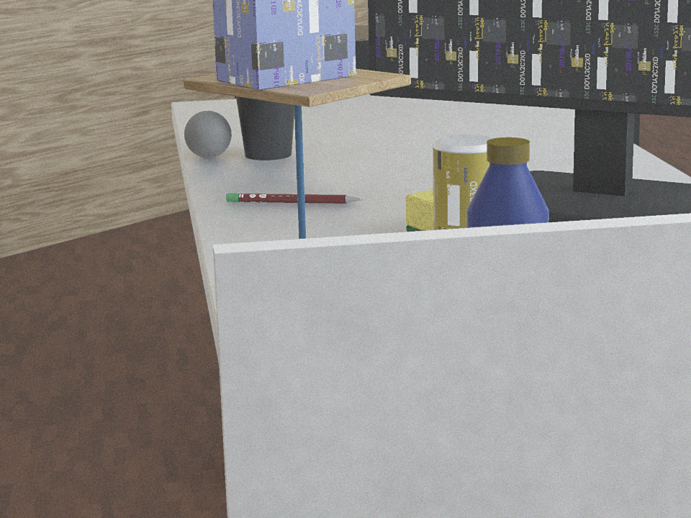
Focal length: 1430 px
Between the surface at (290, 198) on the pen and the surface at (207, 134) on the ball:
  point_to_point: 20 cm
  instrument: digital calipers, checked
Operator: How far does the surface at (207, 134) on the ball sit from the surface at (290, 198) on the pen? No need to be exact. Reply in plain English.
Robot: The stated value is 20 cm.
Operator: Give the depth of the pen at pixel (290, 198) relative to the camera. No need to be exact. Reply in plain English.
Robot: It's 129 cm away.
